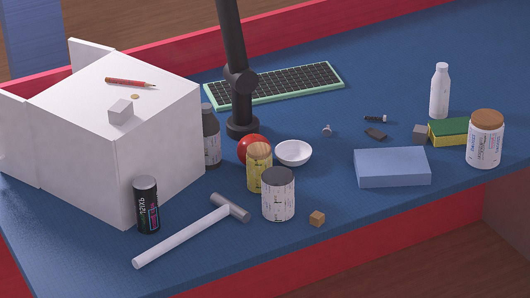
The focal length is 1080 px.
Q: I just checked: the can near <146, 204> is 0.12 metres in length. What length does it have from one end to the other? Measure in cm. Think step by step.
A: Actual size = 12.0 cm (from the question)
So the length is 12.0 cm.
